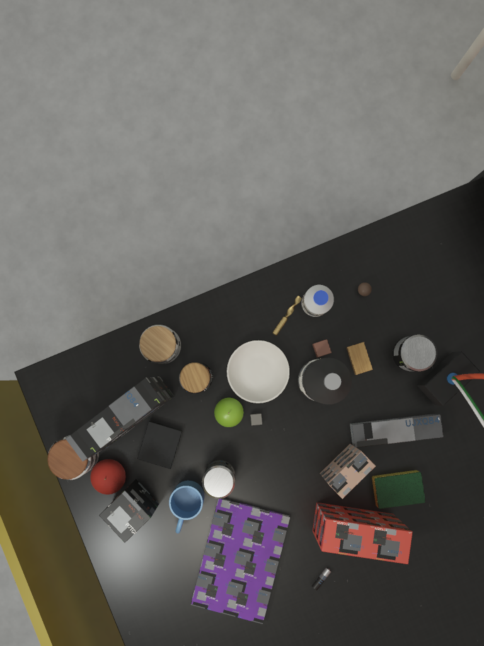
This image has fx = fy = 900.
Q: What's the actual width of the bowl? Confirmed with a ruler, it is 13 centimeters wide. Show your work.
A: Physical size = 13.0 cm (as stated)
No estimate is needed, so the answer is 13.0 cm.
